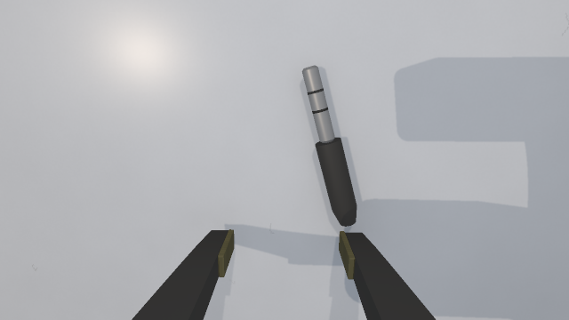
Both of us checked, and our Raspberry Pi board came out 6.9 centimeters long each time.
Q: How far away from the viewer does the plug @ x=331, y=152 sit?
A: Roughly 12.1 centimeters.
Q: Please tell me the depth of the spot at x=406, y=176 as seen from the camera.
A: Roughly 13.4 centimeters.
